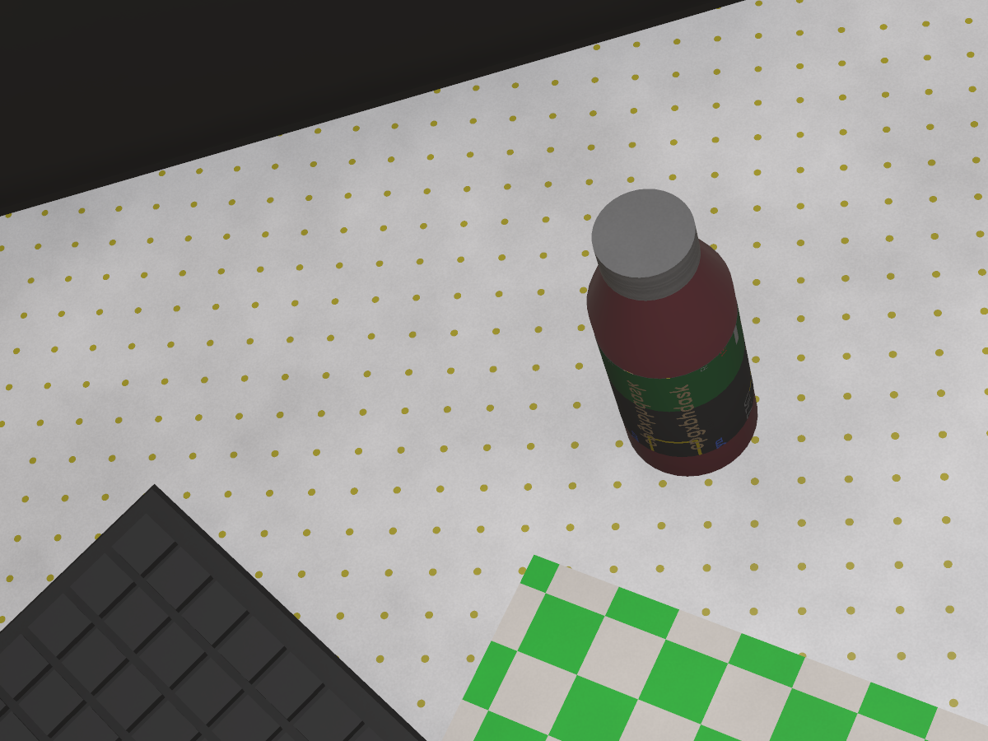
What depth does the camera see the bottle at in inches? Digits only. 23.1
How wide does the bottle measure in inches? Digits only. 1.7
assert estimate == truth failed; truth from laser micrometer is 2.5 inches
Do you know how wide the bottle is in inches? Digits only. 2.5
